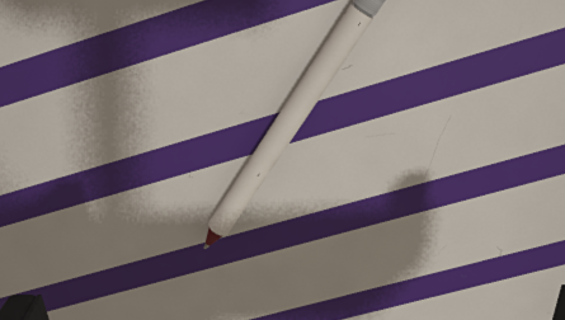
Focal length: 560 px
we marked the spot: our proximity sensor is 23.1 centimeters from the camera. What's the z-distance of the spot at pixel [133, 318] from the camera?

21.8 centimeters

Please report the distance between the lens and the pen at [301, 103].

16.7 centimeters

